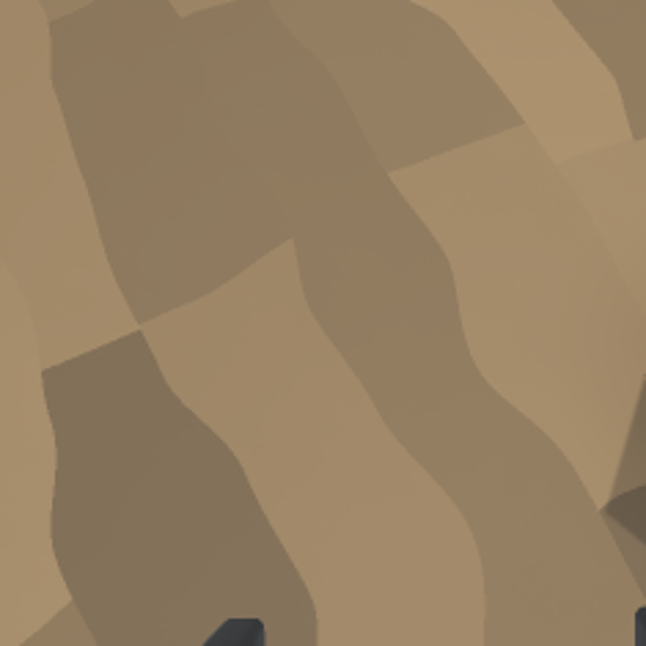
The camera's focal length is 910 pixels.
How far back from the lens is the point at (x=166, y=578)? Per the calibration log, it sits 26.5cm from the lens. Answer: The answer is 26.5cm.
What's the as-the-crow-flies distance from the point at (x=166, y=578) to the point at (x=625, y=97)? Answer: 23.5cm
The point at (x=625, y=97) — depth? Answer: The camera is 33.9cm from the point at (x=625, y=97).
